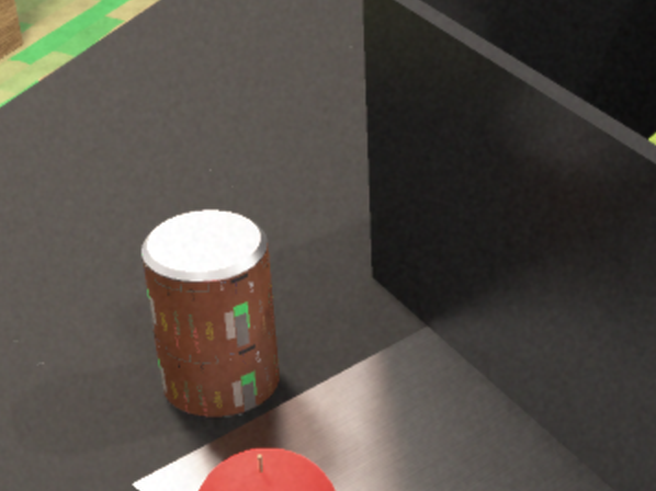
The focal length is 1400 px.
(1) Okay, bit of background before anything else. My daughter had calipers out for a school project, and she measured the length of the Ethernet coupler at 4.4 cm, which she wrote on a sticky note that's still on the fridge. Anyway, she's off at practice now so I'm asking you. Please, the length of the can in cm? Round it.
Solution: 13 cm
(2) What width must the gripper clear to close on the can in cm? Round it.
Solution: 7 cm
